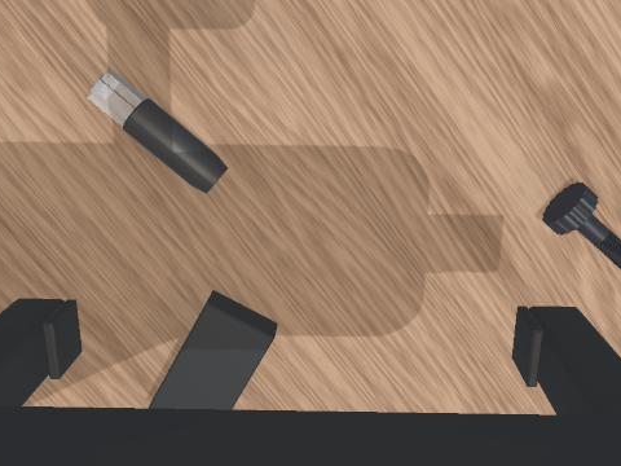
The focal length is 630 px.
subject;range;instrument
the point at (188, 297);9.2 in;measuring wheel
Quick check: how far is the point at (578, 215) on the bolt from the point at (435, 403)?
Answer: 3.6 in
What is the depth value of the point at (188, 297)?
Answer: 9.2 in
